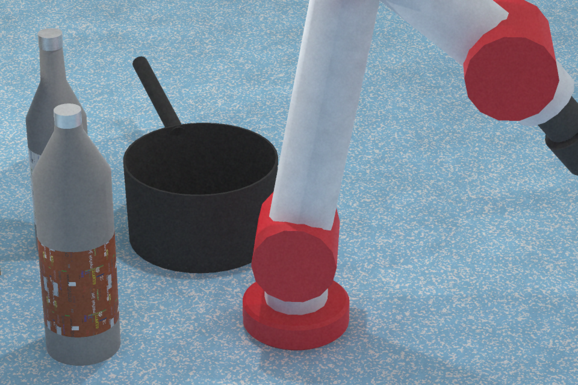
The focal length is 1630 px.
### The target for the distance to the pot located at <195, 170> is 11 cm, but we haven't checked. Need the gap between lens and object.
222 cm

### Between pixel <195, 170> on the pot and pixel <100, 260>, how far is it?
40 cm

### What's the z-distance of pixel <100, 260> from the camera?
184 cm

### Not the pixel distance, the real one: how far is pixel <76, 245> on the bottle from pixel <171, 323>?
21 cm

